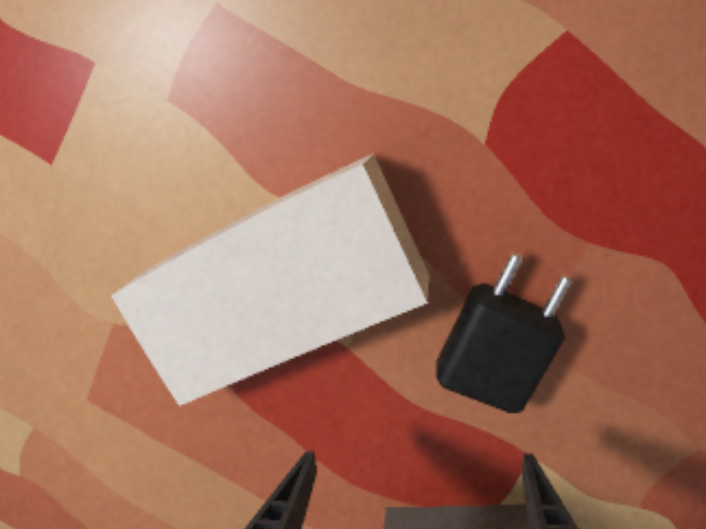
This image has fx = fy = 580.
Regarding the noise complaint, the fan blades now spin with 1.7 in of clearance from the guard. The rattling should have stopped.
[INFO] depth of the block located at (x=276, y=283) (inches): 7.2
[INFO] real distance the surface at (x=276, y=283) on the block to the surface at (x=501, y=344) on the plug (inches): 3
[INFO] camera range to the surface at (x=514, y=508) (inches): 8.9
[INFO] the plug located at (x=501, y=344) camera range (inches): 7.3
